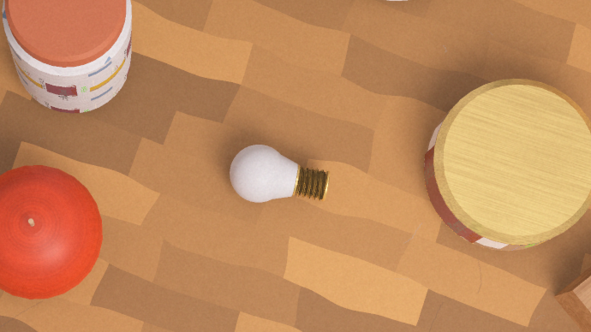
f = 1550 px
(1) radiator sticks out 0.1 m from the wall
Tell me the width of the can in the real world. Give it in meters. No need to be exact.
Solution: 0.09
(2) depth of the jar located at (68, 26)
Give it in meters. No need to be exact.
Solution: 0.71
